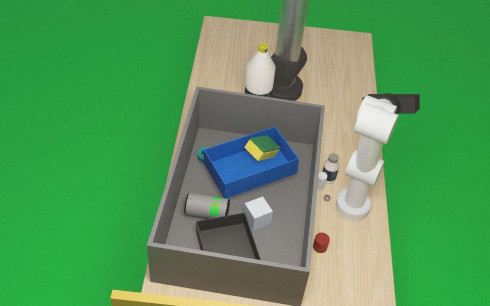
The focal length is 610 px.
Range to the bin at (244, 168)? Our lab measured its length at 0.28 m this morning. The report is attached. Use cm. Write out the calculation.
Real size = 28.0 cm (given)
Edges: (211, 175), (290, 147)
Size in pixels = sqrt((290 - 211)^2 + (175 - 147)^2) = 84 px
Distance from the camera = focal length * real size / size in pixels = 610 * 28.0 / 84 = 203.3 cm
